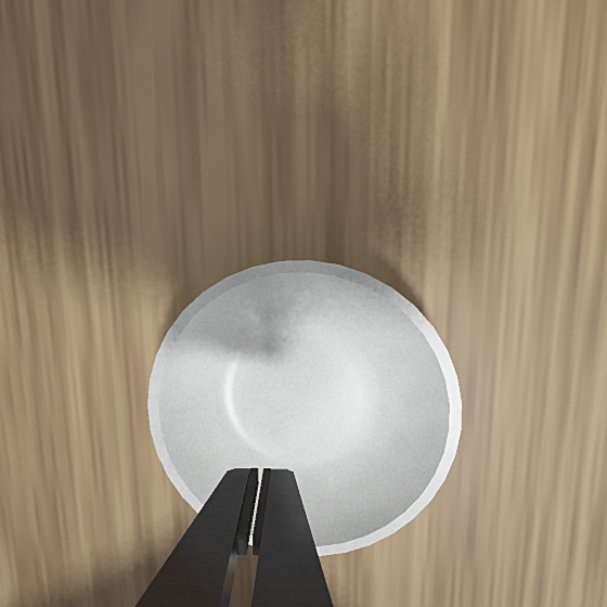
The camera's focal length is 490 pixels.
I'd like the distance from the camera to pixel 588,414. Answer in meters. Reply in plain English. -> About 0.143 metres from the camera.
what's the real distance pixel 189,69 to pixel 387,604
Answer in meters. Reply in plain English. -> About 0.175 metres, straight-line.
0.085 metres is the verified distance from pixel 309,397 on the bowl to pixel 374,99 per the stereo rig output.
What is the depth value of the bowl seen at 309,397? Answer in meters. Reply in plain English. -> 0.143 metres from the camera.
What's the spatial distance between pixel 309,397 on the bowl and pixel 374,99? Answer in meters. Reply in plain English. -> Based on your figure, 0.085 metres.
